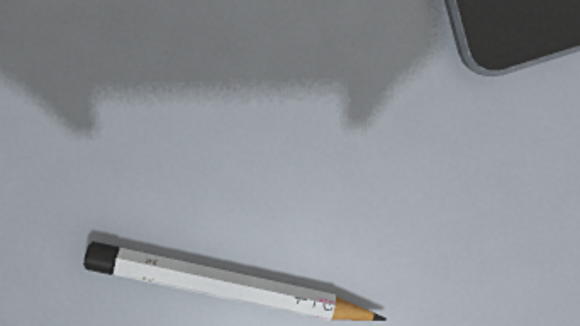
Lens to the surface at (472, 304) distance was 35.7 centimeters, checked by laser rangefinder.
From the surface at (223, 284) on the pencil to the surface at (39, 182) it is 9.6 centimeters.
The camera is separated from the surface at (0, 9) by 32.8 centimeters.
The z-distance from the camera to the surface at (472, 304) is 35.7 centimeters.
